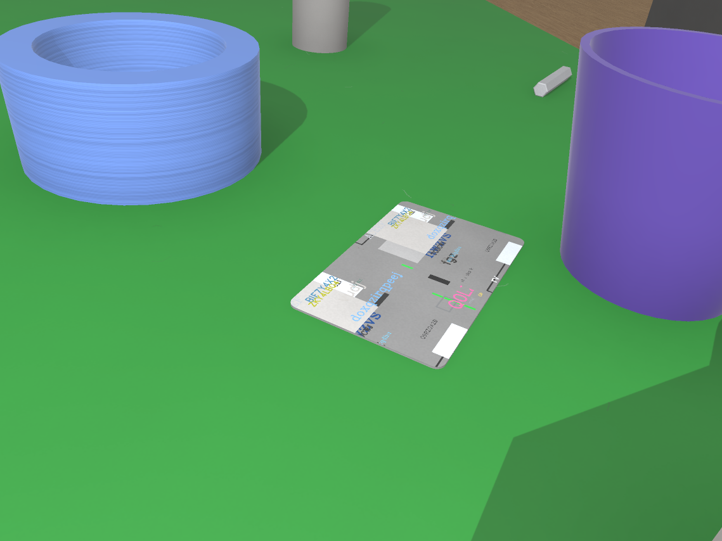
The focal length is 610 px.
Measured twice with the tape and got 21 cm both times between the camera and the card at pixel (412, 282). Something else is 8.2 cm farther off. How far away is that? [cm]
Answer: 29.2 cm.
